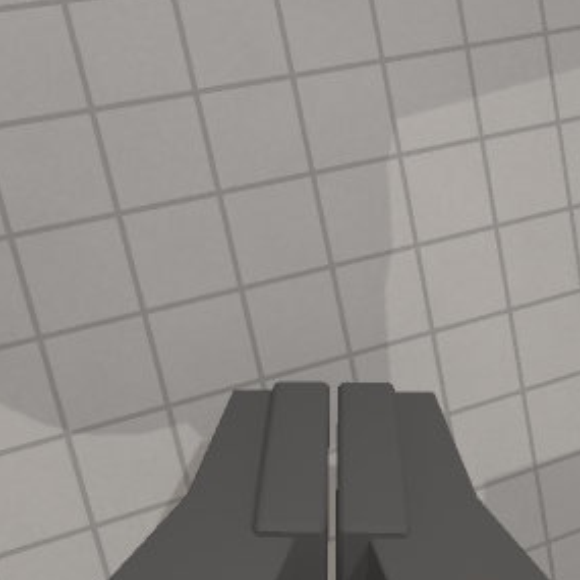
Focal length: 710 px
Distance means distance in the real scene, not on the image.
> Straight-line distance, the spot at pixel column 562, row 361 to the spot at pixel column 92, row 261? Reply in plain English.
The Euclidean distance from the spot at pixel column 562, row 361 to the spot at pixel column 92, row 261 measures 6.5 cm.
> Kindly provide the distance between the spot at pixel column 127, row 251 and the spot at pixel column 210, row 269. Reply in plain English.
Measured point to point, the spot at pixel column 127, row 251 and the spot at pixel column 210, row 269 are 1 cm apart.
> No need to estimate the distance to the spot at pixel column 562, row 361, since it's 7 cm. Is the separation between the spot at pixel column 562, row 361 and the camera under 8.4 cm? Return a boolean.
true
